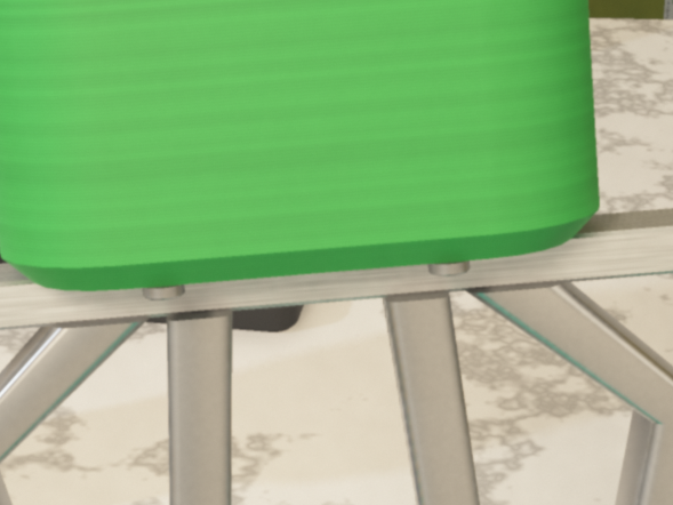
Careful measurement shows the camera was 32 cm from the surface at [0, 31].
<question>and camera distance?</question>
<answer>32 cm</answer>
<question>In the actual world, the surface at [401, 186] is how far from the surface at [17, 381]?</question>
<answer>~6.3 cm</answer>
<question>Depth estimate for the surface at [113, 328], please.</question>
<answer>~33.7 cm</answer>
